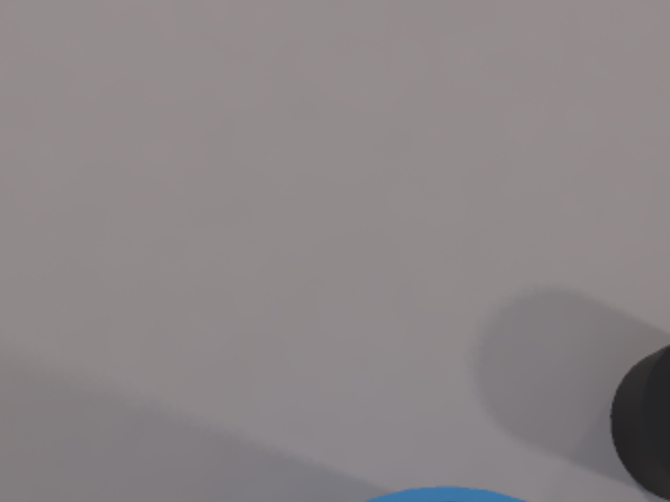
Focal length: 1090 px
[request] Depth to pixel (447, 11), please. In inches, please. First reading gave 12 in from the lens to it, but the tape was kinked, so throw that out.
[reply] 13 in
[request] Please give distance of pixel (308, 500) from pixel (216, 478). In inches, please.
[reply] 1 in
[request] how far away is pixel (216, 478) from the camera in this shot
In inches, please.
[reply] 11.5 in
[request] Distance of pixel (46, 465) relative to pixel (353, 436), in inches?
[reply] 3.3 in
